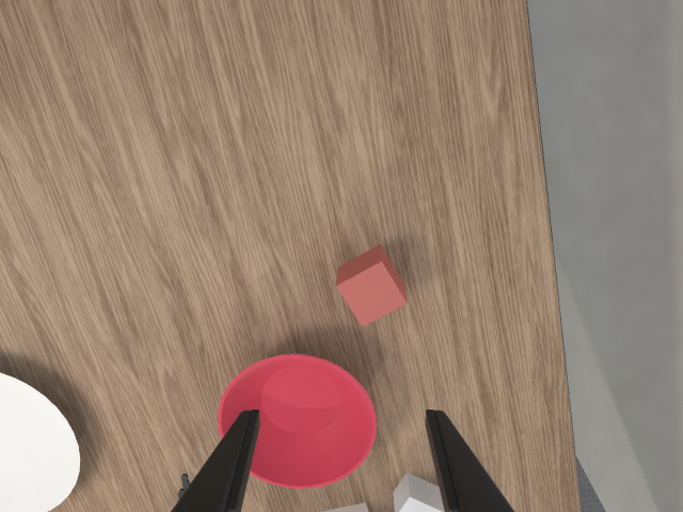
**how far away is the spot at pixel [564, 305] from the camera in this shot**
145 centimetres

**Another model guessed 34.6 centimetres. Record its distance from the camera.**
145 centimetres

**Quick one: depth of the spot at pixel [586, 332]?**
130.3 centimetres

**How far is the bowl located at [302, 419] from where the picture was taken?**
52.6 centimetres

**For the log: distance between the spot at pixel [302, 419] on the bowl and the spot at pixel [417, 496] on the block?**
12.7 centimetres

